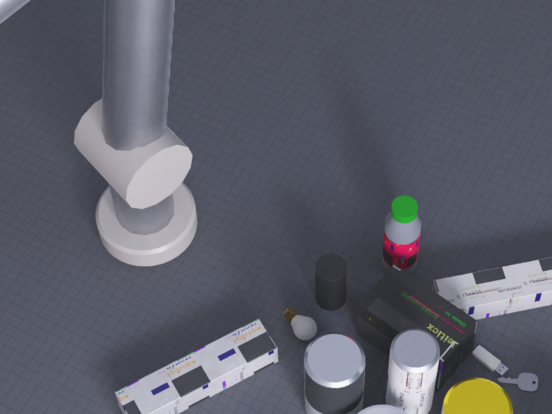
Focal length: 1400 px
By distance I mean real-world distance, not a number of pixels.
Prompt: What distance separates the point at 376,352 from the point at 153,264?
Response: 0.29 m.

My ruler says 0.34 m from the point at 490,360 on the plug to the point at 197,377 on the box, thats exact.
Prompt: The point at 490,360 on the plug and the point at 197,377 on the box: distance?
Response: 0.34 m.

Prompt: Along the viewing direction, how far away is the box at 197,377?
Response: 1.58 m.

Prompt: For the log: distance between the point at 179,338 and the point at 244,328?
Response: 0.09 m.

